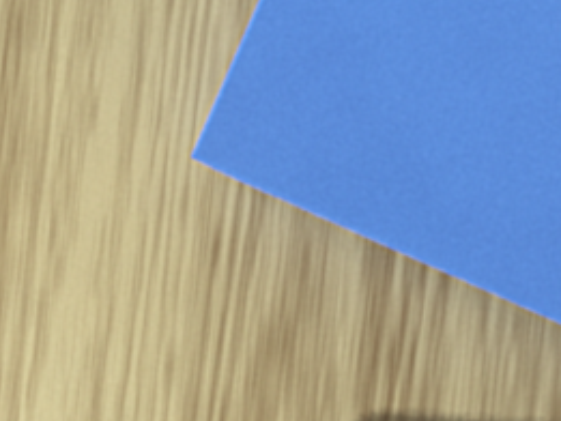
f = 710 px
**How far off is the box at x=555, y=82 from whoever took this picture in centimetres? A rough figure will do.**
~11 centimetres

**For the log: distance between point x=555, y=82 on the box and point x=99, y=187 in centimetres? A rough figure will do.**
~9 centimetres

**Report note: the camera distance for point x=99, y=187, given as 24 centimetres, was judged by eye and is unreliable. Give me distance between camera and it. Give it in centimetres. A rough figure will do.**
~15 centimetres

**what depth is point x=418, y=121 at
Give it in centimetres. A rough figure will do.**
~12 centimetres

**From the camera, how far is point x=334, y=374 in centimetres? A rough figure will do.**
~14 centimetres

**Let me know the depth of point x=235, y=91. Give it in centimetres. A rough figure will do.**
~12 centimetres

